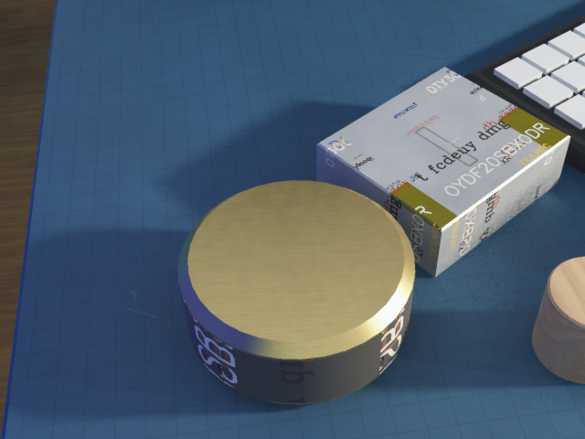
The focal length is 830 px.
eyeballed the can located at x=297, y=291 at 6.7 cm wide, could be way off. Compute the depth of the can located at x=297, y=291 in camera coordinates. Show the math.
Physical size ≈ 8.0 cm
Endpoints: (180, 292), (412, 292)
Size in pixels = 412 - 180 = 232 px
Depth = focal length · physical size / size in pixels = 830 · 8.0 / 232 = 28.6 cm
